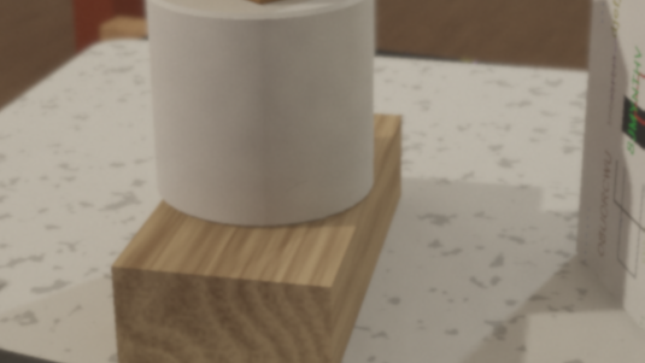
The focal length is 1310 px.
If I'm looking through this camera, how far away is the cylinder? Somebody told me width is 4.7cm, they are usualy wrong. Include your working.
True size ≈ 6.1 cm
Edge pixels: (152, 95), (373, 97)
Size in pixels = √((373 - 152)² + (97 - 95)²) = 221 px
Distance from the camera = focal length · true size / size in pixels = 1310 · 6.1 / 221 = 36.2 cm
